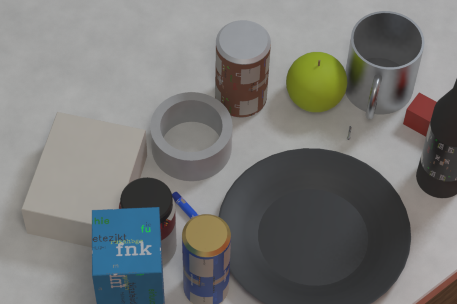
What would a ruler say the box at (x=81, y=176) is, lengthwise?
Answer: Estimated 0.15m.
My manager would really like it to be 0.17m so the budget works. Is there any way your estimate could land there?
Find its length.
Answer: 0.15m end to end.
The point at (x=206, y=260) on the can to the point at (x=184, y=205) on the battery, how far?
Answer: Around 0.18m, point to point.
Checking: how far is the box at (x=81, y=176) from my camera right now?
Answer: It's 1.5m away.
